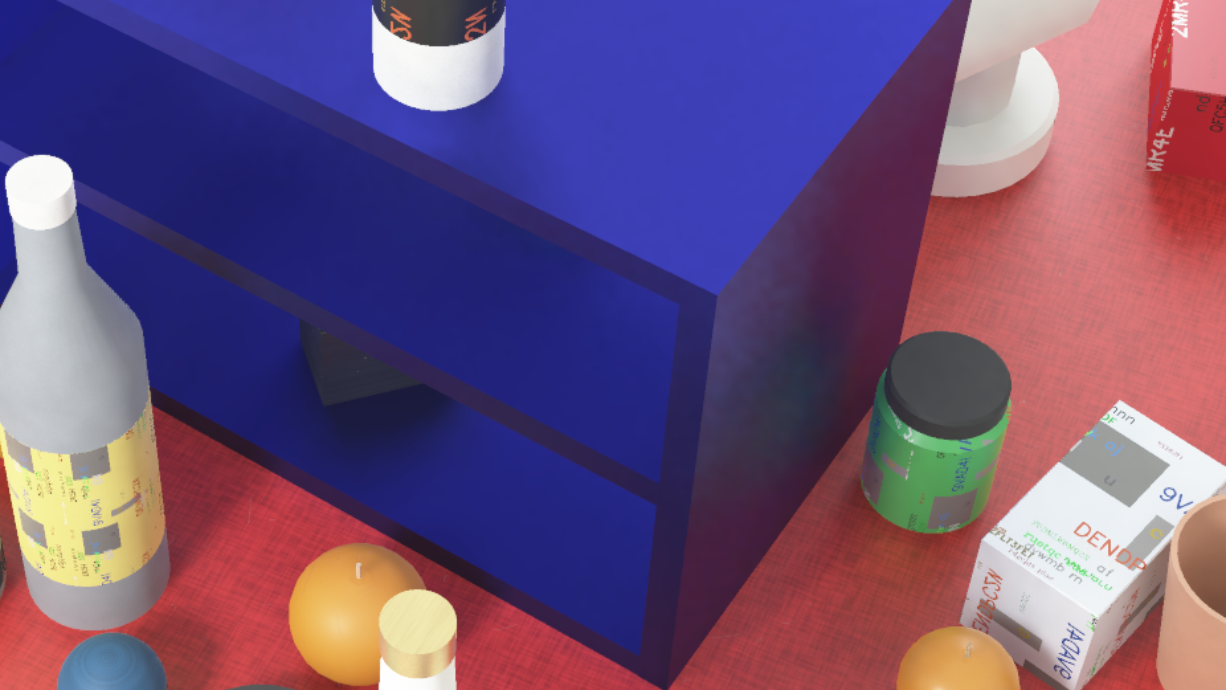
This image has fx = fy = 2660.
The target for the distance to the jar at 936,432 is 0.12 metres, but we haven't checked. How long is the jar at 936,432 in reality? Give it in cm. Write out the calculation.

Distance from the camera ≈ 139.5 cm
Opposite edges: (911, 530), (960, 333)
Size in the image = sqrt((960 - 911)^2 + (530 - 333)^2) = 203 px
Real size = distance from the camera * size in the image / focal length = 139.5 * 203 / 2660 = 10.6 cm
